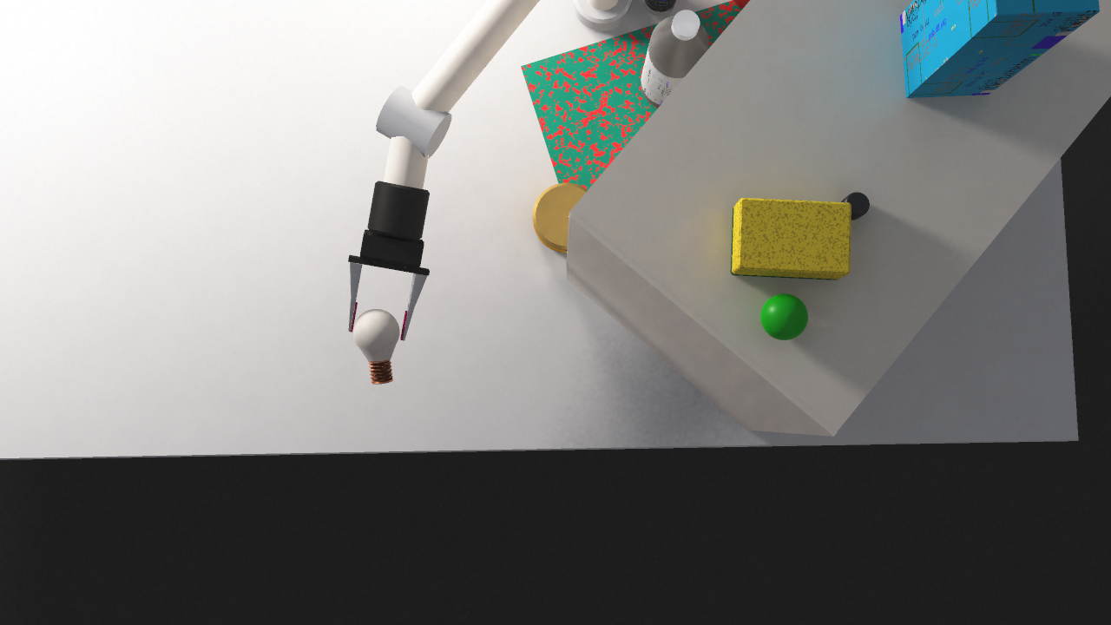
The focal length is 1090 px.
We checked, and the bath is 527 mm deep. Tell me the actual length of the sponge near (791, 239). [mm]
99 millimeters.
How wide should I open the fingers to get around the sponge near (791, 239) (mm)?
65 millimeters.
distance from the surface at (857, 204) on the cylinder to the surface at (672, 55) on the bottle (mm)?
381 millimeters.
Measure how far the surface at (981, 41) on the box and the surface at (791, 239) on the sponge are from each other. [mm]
210 millimeters.
